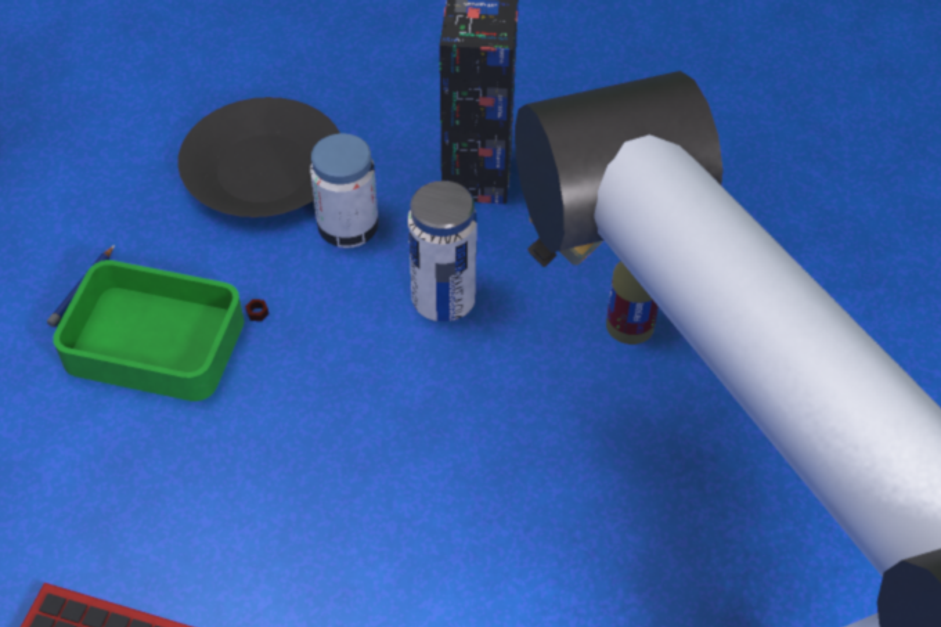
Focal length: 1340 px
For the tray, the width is 15.9 centimeters.
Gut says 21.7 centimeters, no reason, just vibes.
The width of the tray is 15.9 centimeters.
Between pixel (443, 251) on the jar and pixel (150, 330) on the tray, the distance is 29.7 centimeters.
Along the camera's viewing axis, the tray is 126 centimeters out.
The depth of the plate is 139.4 centimeters.
